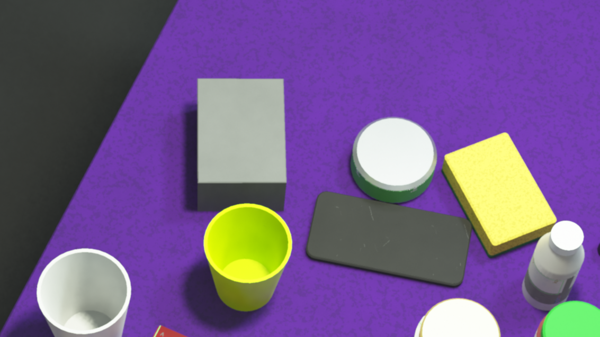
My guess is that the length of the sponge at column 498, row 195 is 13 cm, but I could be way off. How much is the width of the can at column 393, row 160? I'd put it at 8 cm.
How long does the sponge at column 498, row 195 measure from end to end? It comes to about 11 cm.
